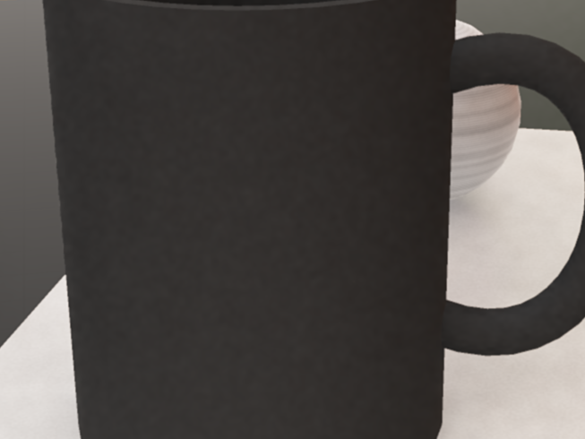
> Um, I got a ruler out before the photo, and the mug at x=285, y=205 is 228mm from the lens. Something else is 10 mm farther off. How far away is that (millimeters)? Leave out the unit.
238
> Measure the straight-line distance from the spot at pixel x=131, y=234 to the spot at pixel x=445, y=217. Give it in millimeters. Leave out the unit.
62
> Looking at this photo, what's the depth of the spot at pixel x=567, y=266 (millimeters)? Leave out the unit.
259
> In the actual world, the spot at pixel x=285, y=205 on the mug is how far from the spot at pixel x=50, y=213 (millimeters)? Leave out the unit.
195
